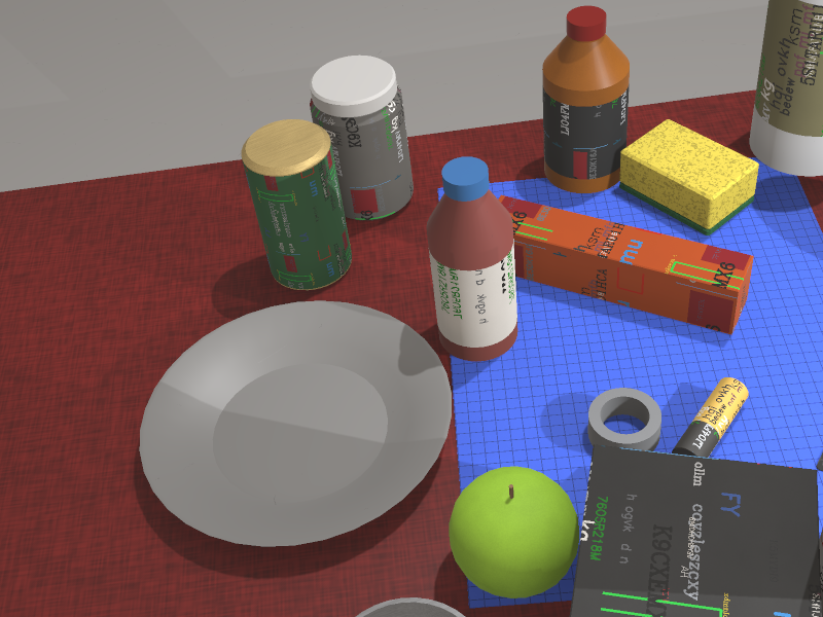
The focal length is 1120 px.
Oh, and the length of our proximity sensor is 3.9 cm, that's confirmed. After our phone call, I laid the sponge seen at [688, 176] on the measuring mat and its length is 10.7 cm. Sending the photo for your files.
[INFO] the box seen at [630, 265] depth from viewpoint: 81.5 cm
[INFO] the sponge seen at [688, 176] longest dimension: 10.7 cm
